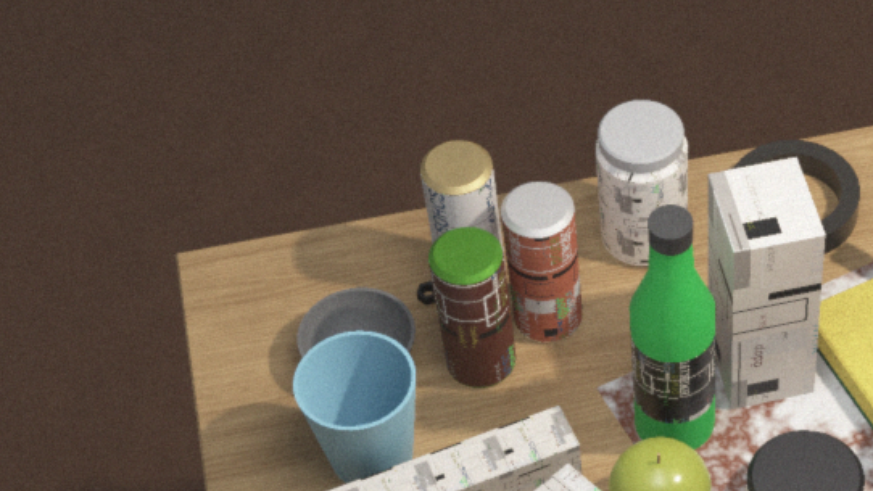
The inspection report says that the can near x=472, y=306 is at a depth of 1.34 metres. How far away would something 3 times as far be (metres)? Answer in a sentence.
Going by the figure you gave, it's 4.02 metres.
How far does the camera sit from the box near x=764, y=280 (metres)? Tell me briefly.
1.3 metres.
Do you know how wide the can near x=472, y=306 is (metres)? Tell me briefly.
0.05 metres wide.
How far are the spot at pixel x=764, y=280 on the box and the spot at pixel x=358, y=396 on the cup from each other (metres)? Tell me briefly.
Straight line: 0.28 metres.
